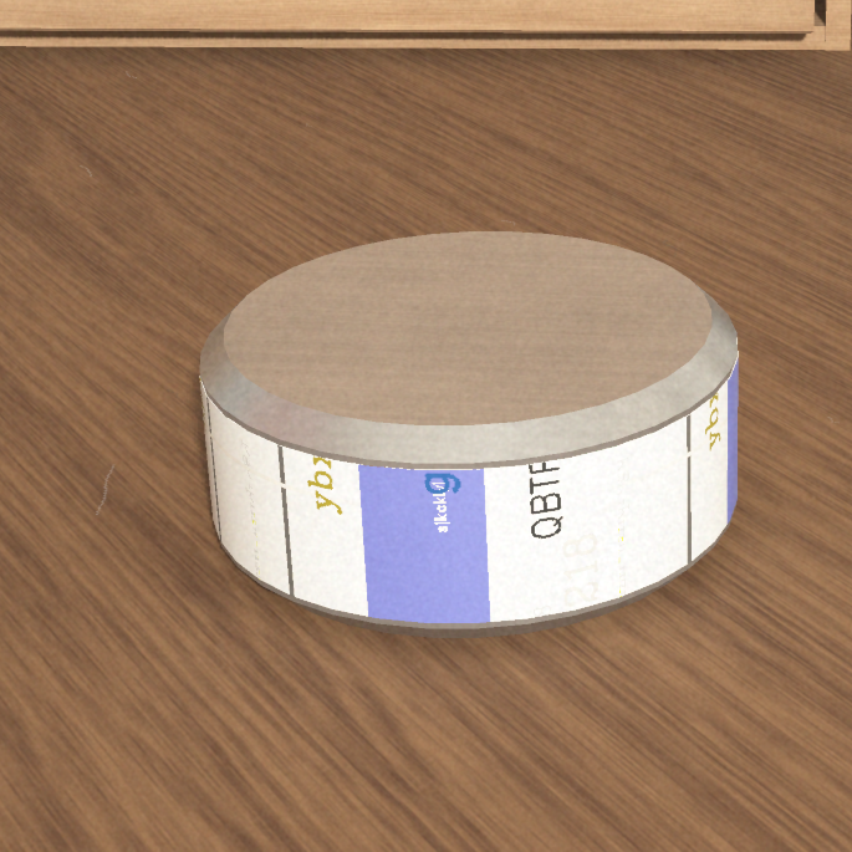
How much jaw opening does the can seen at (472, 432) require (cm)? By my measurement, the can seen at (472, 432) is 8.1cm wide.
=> 8.1cm.
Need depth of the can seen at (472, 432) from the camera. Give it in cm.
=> 32cm.
